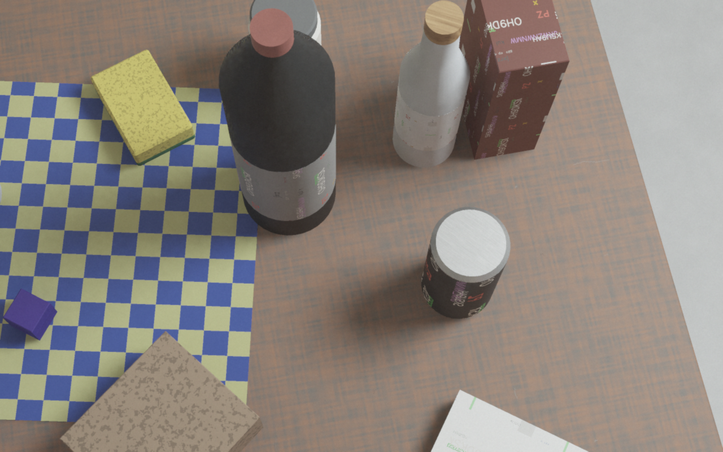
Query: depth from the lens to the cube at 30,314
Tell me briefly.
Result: 1017 mm or so.
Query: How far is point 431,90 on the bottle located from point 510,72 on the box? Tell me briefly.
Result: Estimated: 67 mm.
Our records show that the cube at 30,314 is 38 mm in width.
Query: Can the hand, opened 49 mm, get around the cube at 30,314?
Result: Yes
